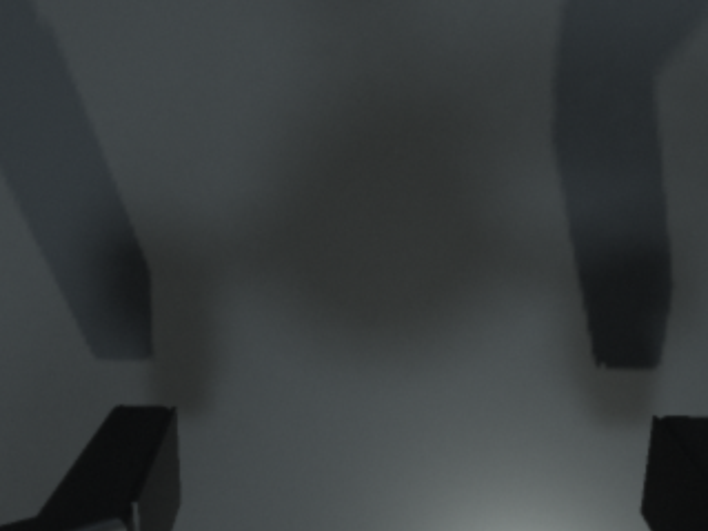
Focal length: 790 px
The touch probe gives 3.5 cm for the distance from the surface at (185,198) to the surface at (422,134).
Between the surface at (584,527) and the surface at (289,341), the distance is 5.8 cm.
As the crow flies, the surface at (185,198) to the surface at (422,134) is 3.5 cm.
